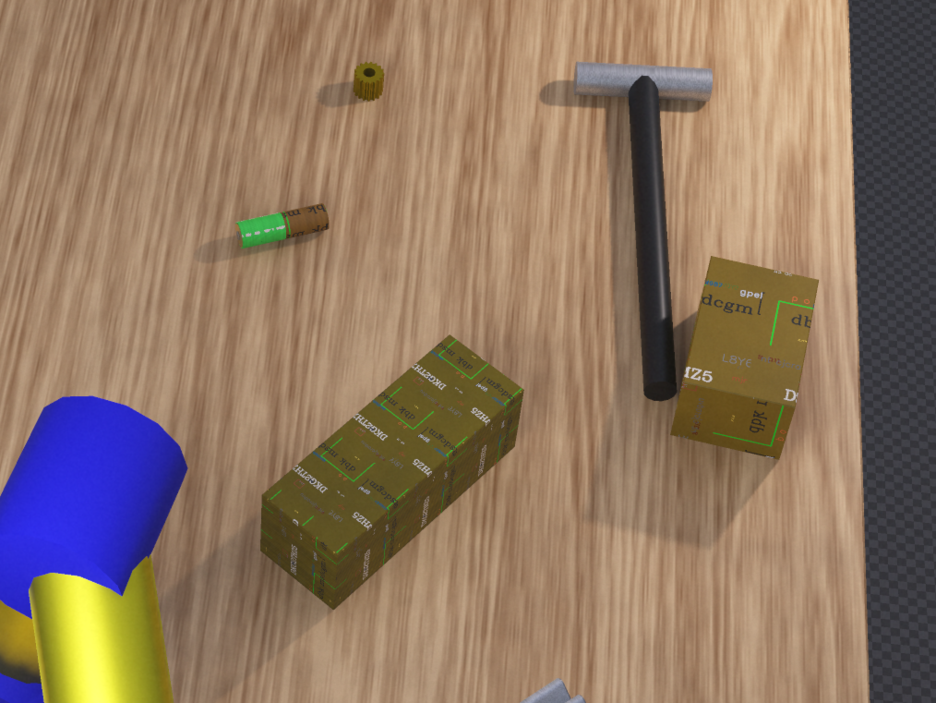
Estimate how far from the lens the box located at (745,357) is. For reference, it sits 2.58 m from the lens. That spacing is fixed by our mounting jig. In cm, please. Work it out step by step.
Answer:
Depth = 258.0 cm (as stated)
No estimate is needed, so the answer is 258.0 cm.
